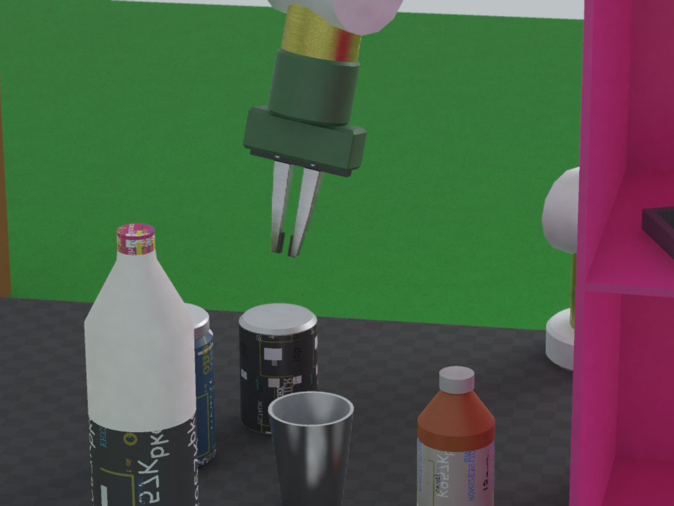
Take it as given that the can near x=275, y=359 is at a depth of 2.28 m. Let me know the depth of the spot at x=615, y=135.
2.05 m
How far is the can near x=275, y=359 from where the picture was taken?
2.28 m
